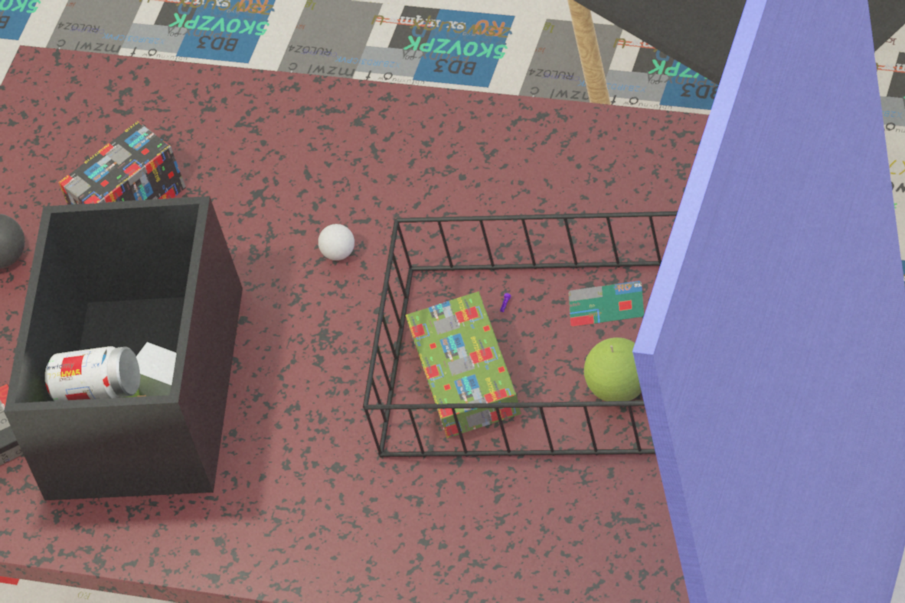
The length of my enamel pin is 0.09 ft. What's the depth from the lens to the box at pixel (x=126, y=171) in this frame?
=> Approximately 14 ft.
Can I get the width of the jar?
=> Approximately 0.2 ft.
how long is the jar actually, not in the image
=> Approximately 0.3 ft.
